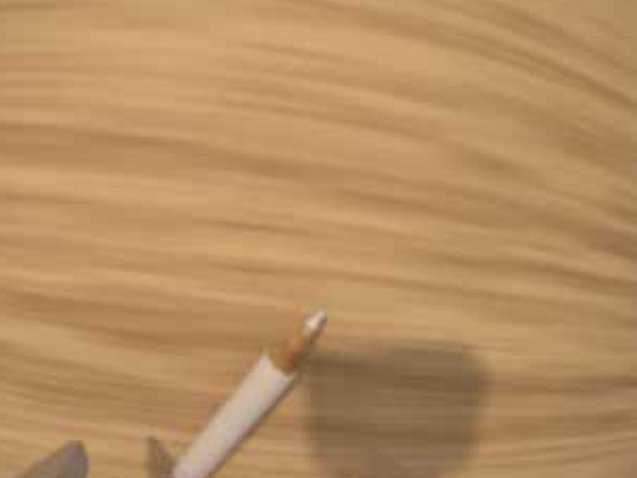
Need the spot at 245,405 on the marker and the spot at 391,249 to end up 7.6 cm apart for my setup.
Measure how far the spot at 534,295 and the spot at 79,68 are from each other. I'd say 15.8 cm.
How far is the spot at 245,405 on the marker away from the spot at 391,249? They're about 6.7 cm apart.
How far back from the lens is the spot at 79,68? Somewhere near 10.1 cm.
